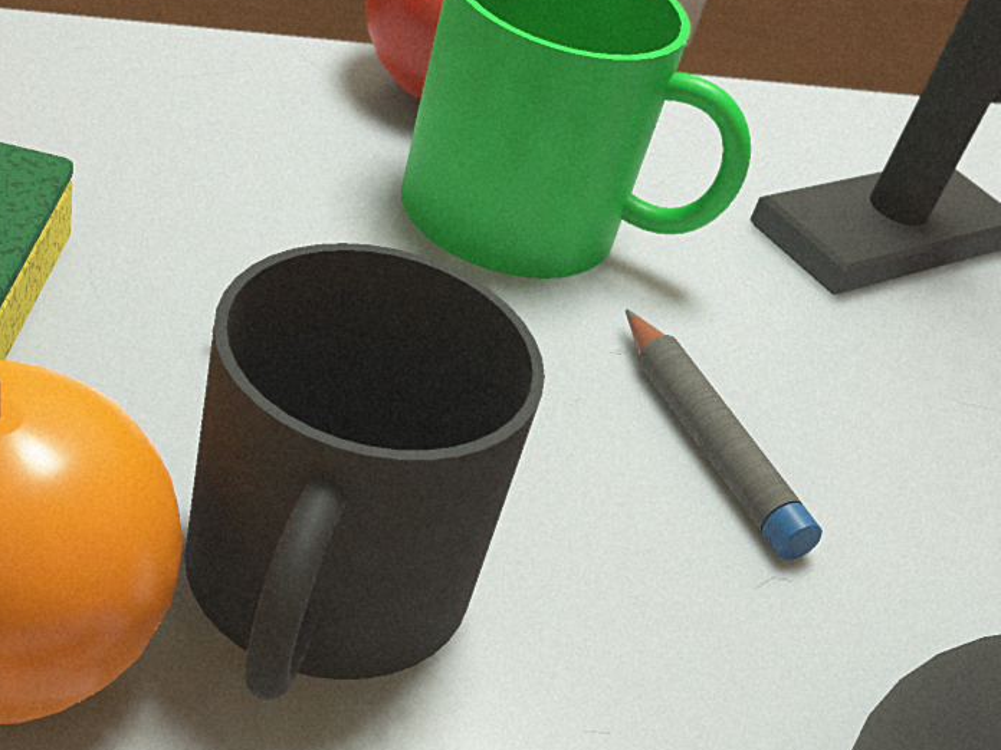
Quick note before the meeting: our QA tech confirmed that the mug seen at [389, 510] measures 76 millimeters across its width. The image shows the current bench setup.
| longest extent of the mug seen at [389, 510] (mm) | 113 |
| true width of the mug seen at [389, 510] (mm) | 76 |
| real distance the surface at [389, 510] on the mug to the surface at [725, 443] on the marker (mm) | 165 |
